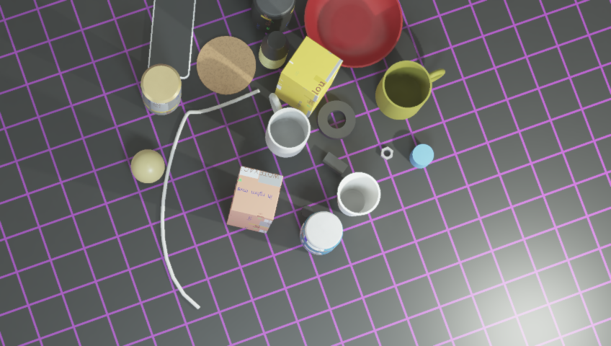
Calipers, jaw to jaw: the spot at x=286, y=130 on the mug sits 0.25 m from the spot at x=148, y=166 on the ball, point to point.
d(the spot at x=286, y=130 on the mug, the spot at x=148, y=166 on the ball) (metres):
0.25
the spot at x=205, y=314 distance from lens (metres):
2.86
